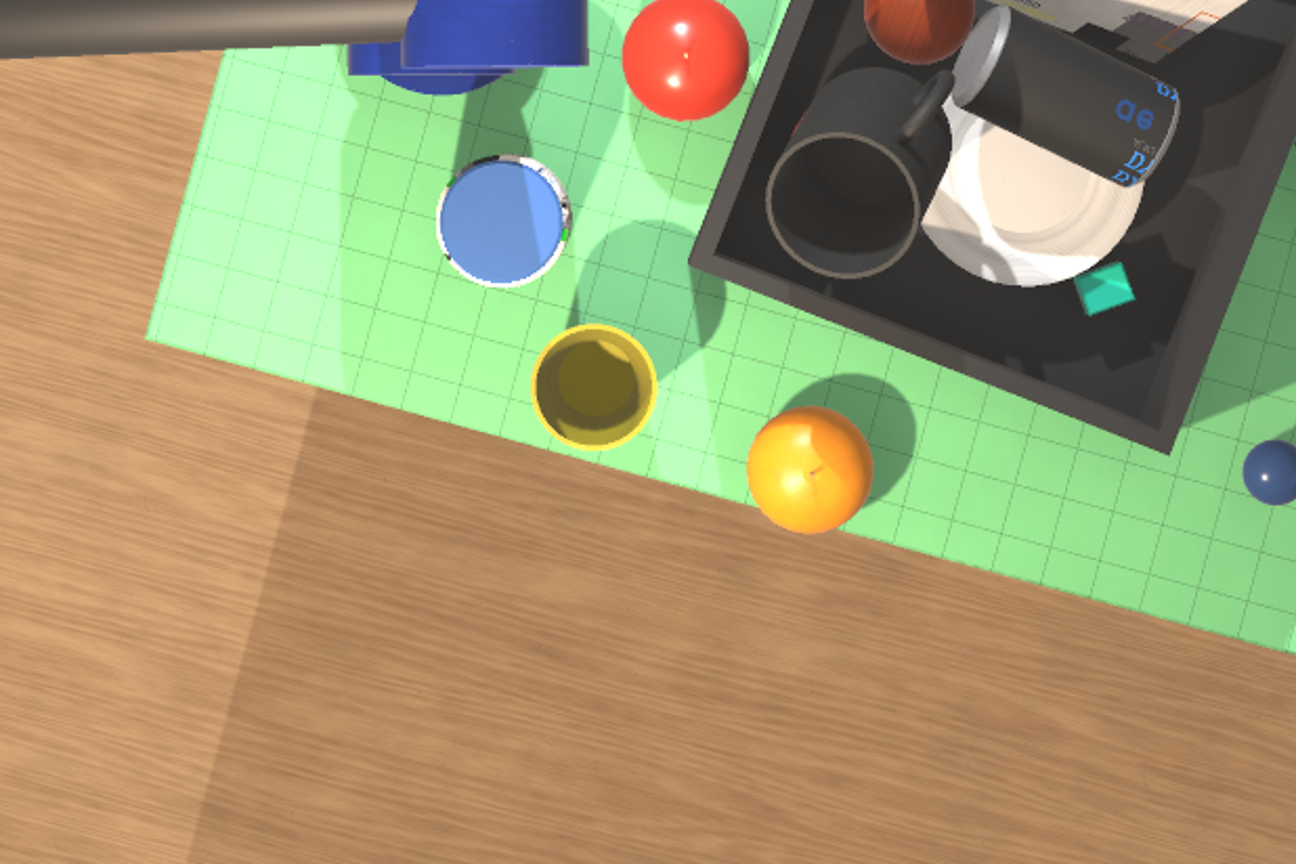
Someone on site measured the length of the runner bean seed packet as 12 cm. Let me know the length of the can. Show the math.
Distance ≈ 274.6 cm
Opposite edges: (963, 46), (1166, 146)
Size in pixels = √((1166 − 963)² + (146 − 46)²) = 226 px
Focal length ≈ 4710 px
Real size = distance × size in pixels / focal length = 274.6 × 226 / 4710 = 13.2 cm
